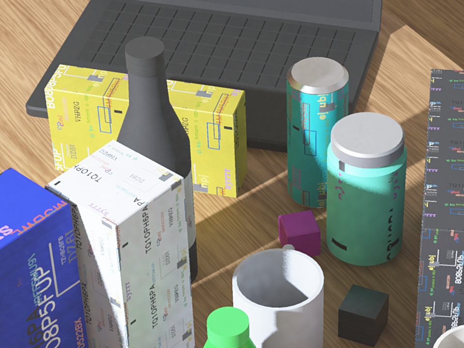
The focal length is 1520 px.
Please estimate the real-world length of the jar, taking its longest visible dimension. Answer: 13.3 cm
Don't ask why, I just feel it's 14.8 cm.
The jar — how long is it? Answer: 13.3 cm
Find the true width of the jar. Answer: 6.5 cm
